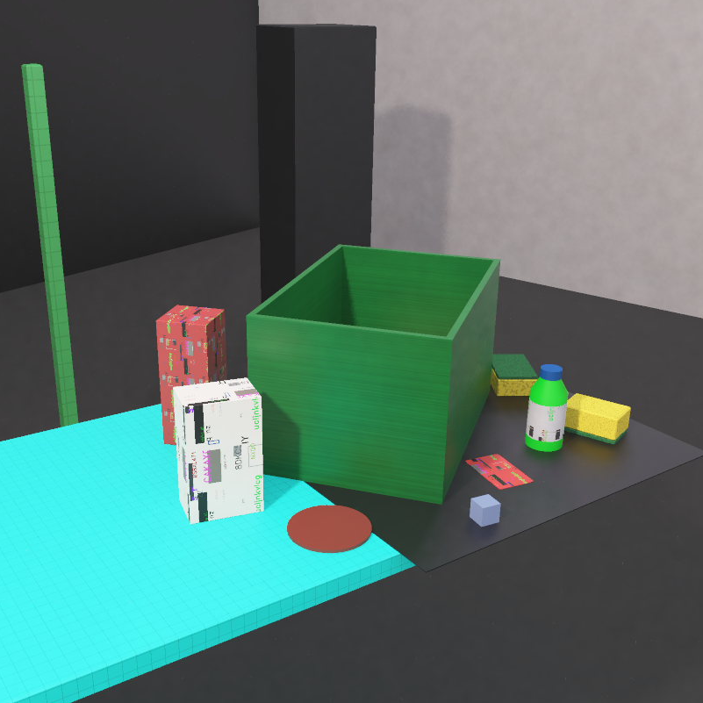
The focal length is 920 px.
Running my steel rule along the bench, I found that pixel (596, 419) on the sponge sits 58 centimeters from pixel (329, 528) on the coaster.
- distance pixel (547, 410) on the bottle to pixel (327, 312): 48 centimeters
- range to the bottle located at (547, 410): 161 centimeters
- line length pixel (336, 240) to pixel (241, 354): 107 centimeters
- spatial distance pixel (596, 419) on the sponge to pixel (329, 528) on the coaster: 58 centimeters
